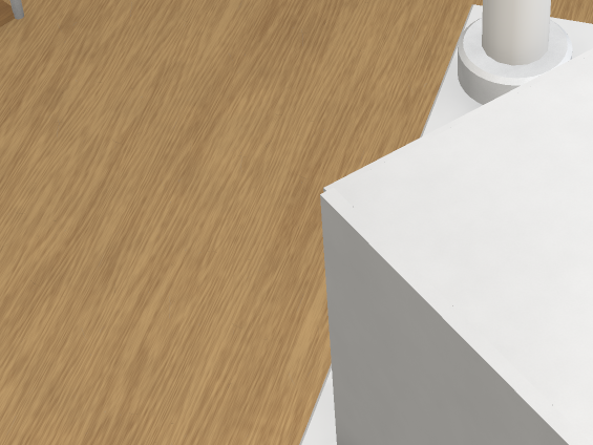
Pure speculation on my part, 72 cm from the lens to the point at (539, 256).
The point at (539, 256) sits 90.6 cm from the camera.
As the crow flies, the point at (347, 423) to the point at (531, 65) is 36.8 cm.
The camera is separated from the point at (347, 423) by 107.4 cm.
